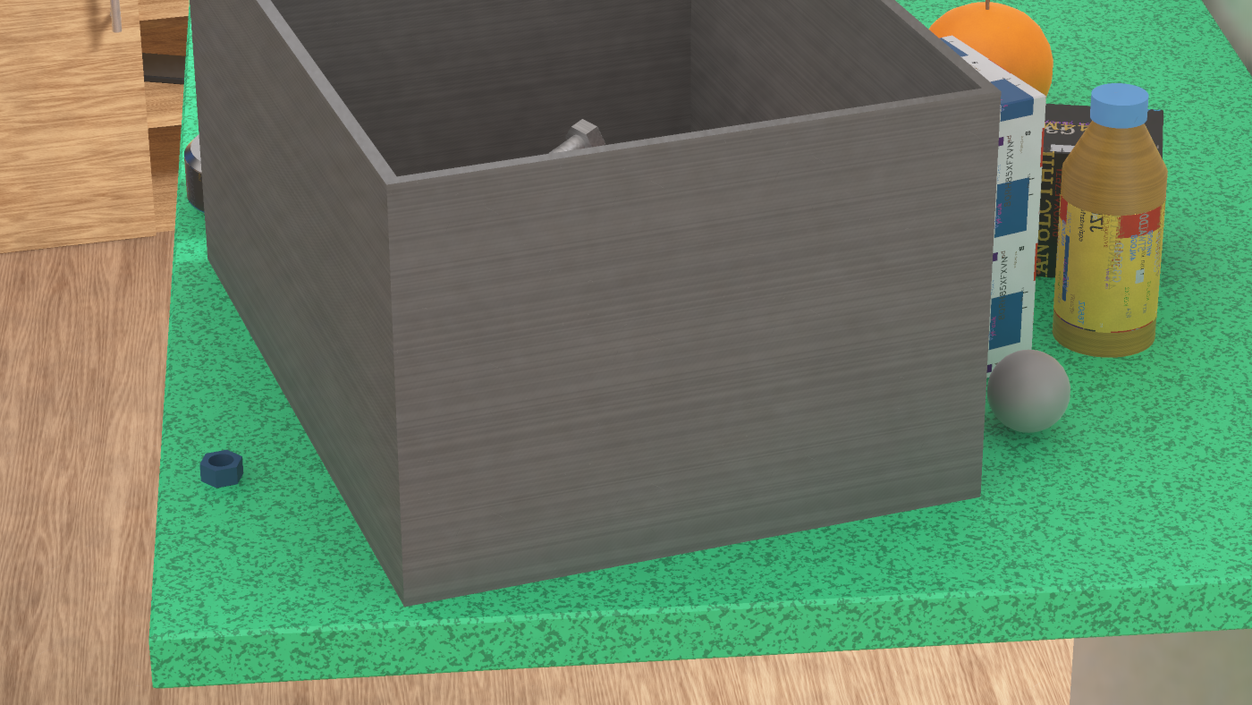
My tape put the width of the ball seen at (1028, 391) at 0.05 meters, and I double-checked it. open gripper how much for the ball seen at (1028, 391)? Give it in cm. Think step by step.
Real size ≈ 5.0 cm (your figure)
Answer: 5.0 cm
